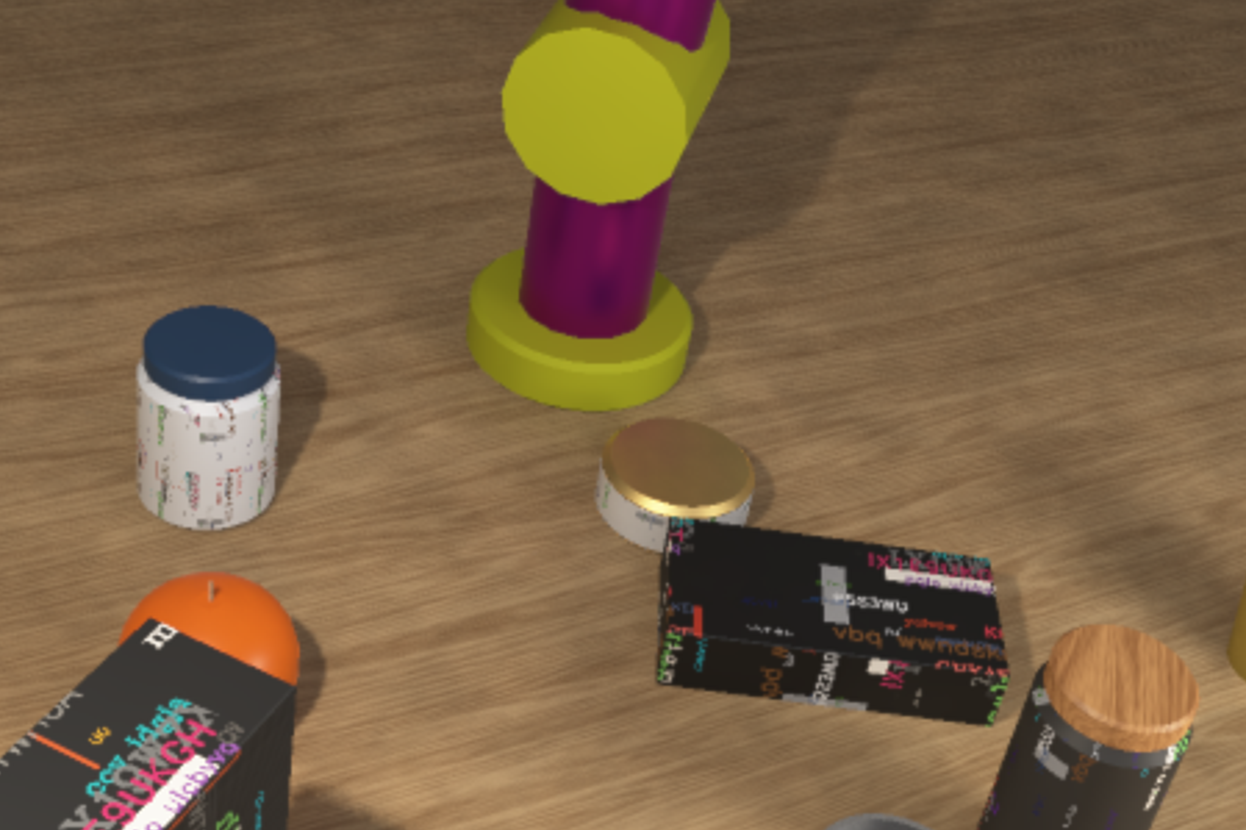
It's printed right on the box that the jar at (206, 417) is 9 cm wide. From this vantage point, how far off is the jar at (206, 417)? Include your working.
Real span = 9.0 cm (your figure)
Edges: (137, 417), (276, 417)
Span in the image = 276 - 137 = 139 px
Focal length ≈ 1940 px
Depth = focal length * real span / span in the image = 1940 * 9.0 / 139 = 125.6 cm
